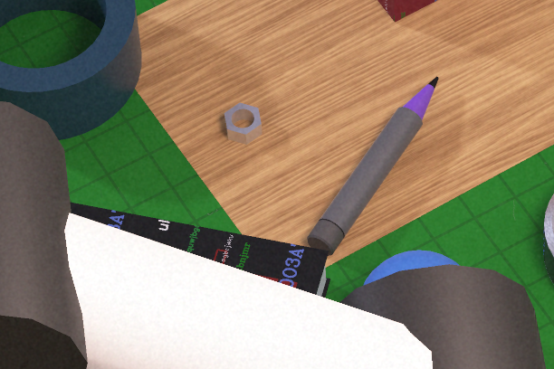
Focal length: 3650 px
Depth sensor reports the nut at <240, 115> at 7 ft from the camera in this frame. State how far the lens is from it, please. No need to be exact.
That's 7 ft.

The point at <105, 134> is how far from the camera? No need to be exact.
Depth: 7 ft.

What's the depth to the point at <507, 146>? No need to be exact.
The depth is 7 ft.

